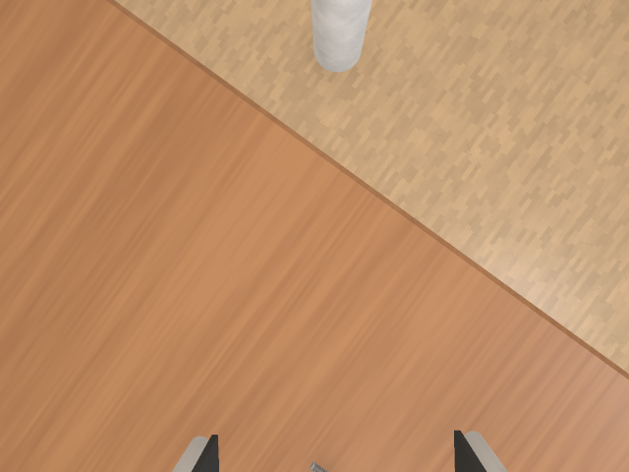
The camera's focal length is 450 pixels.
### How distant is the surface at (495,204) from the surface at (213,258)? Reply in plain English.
About 79.2 centimeters apart.

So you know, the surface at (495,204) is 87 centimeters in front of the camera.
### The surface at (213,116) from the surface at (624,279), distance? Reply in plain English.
Straight line: 96.2 centimeters.

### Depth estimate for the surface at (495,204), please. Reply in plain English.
87 centimeters, going by the figure you gave.

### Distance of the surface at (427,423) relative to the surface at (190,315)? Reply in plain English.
It comes to 9.1 centimeters.

